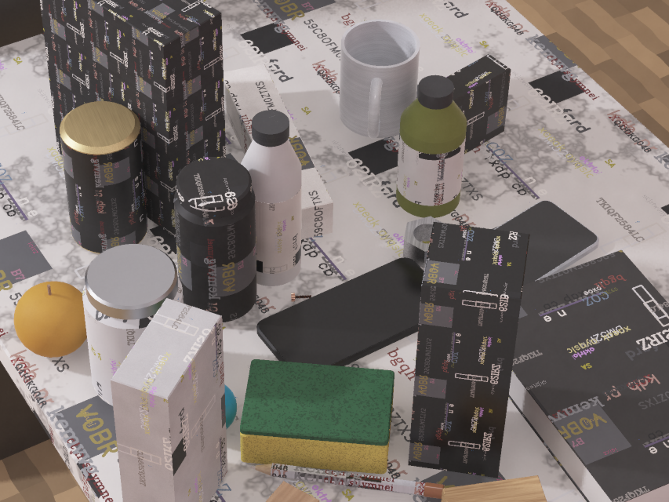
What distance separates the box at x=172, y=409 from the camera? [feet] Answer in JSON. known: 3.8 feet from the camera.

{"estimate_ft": 3.8}

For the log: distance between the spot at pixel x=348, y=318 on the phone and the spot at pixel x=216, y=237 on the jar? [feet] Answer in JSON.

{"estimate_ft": 0.4}

